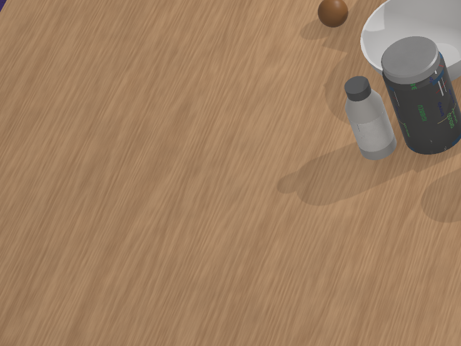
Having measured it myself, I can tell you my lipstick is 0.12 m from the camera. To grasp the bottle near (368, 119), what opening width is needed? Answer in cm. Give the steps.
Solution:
Depth ≈ 263.6 cm
Edge pixels: (350, 124), (386, 111)
Apparent size = √((386 − 350)² + (124 − 111)²) = 38 px
Focal length ≈ 2210 px
Real size = depth × apparent size ÷ focal length = 263.6 × 38 ÷ 2210 = 4.5 cm
